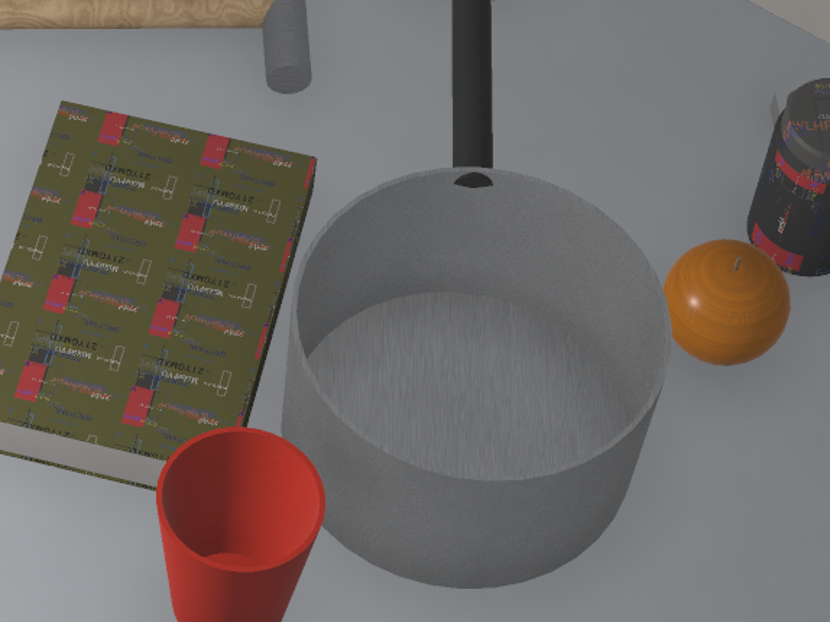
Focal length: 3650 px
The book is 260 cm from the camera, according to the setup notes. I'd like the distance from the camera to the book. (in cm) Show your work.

Depth = 260.0 cm (your figure)
No estimate is needed, so the answer is 260.0 cm.
